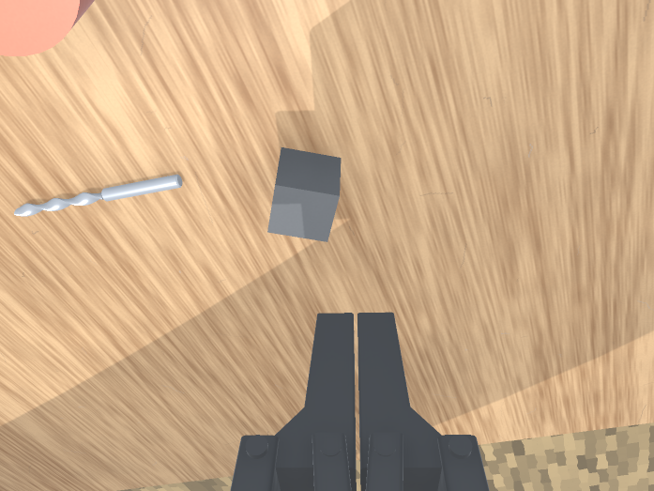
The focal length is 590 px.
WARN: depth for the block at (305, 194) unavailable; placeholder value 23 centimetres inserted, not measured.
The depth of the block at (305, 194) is 18 centimetres.
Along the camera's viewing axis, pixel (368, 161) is 19.5 centimetres out.
